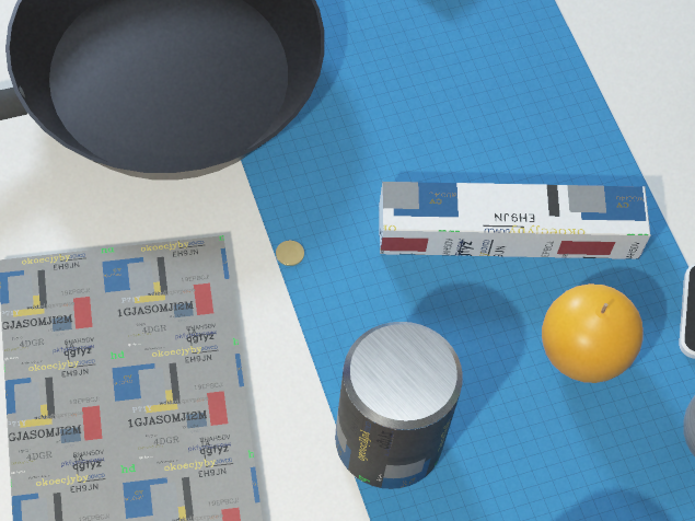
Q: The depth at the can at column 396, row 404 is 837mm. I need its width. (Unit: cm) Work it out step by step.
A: Distance ≈ 83.7 cm (as stated)
Edges: (341, 396), (453, 414)
Size in pixels = √((453 - 341)² + (414 - 396)²) = 113 px
Focal length ≈ 1360 px
True size = distance · size in pixels / focal length = 83.7 · 113 / 1360 = 7.0 cm
